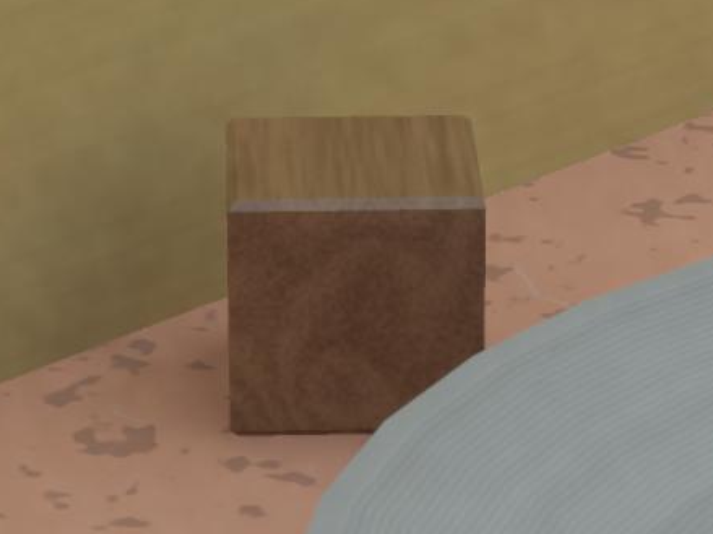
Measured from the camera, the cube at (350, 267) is 50.8 cm away.
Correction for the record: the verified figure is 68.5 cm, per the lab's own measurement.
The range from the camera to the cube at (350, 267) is 68.5 cm.
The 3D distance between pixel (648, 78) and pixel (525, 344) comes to 17.4 cm.
